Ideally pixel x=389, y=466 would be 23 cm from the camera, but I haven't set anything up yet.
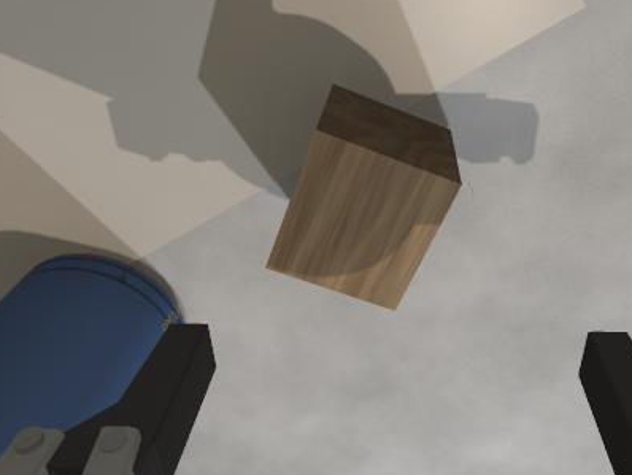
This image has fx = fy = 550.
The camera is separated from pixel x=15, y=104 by 21.6 cm.
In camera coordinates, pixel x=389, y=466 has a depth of 30.6 cm.
